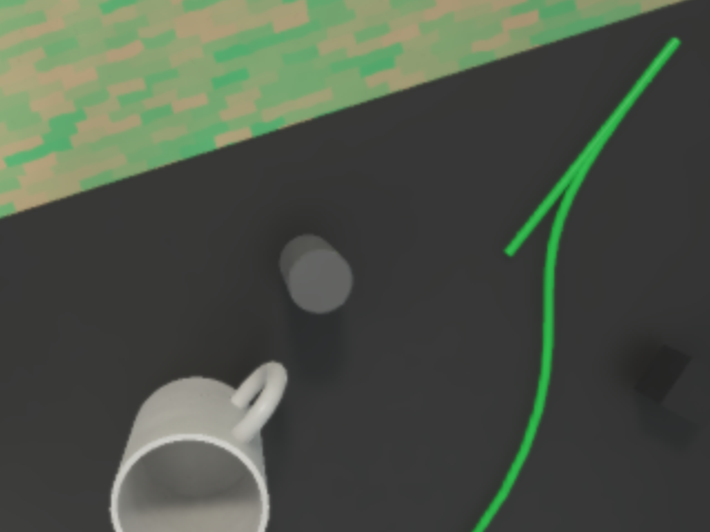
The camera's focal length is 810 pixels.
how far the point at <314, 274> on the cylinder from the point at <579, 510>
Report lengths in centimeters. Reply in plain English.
Close to 24.3 centimeters.
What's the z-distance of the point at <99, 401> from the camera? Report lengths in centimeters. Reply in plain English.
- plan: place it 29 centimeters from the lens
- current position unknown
About 45.3 centimeters from the camera.
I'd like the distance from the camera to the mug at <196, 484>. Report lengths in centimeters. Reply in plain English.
I'd estimate 46.5 centimeters.
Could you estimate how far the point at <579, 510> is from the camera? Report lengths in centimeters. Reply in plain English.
50.9 centimeters or so.
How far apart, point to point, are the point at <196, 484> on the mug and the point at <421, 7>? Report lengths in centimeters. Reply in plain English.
approx 82.1 centimeters
